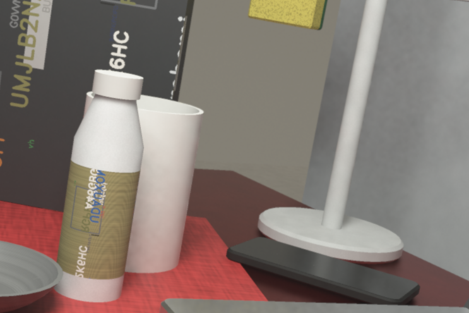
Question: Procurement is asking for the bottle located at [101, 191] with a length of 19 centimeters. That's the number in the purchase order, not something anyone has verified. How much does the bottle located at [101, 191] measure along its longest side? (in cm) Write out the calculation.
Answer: Depth ≈ 56.0 cm
Edges: (85, 301), (119, 72)
Size in the image = √((119 - 85)² + (301 - 72)²) = 232 px
Focal length ≈ 920 px
Actual size = depth · size in the image / focal length = 56.0 · 232 / 920 = 14.1 cm
